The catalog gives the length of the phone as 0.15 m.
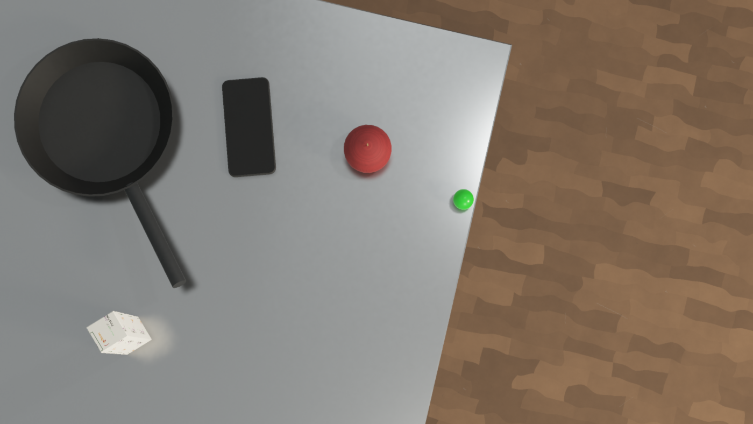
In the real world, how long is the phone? 0.15 m
